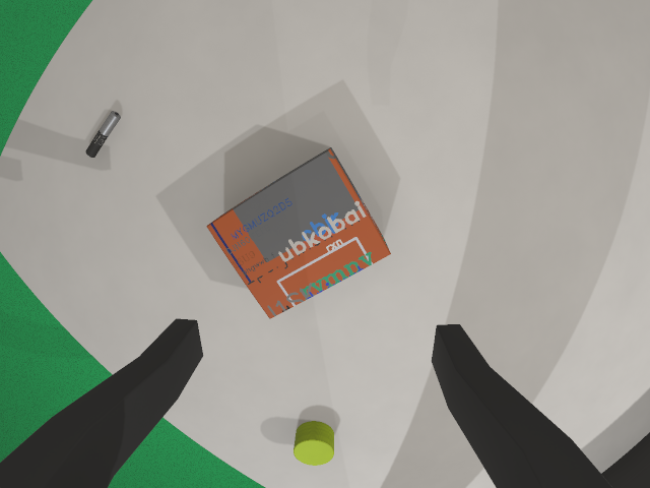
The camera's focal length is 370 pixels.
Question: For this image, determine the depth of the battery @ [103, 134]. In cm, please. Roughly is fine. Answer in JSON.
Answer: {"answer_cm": 26}

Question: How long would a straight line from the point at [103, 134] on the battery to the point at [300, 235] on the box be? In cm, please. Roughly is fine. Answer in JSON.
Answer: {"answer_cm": 19}

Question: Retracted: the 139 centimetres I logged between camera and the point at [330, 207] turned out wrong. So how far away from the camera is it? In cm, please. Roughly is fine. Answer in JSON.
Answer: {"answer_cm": 24}

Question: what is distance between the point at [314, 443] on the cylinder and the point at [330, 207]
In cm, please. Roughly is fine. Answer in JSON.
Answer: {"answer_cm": 23}

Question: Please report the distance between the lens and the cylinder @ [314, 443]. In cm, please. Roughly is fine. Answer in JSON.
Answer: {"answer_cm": 32}

